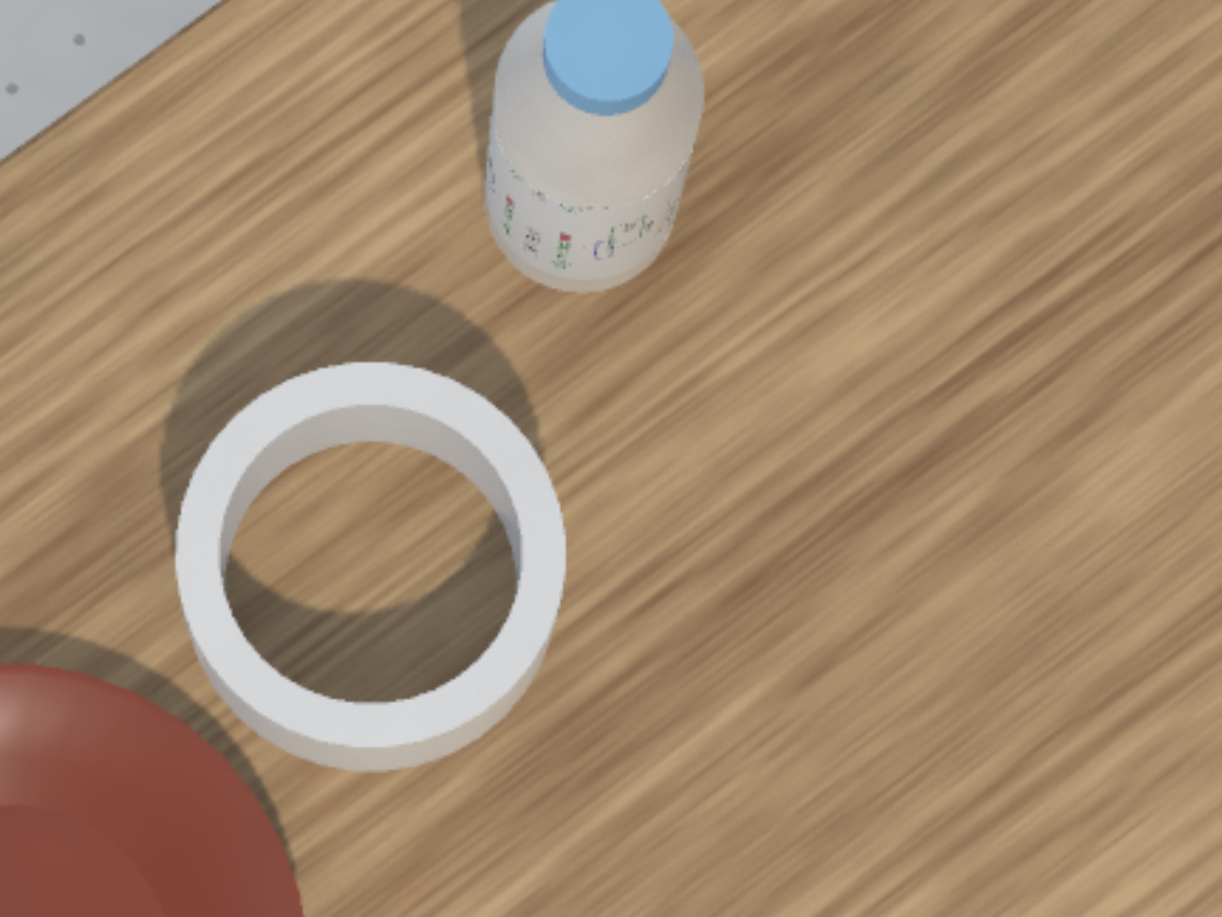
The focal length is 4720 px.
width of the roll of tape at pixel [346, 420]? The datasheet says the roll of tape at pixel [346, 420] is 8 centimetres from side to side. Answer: 8 centimetres
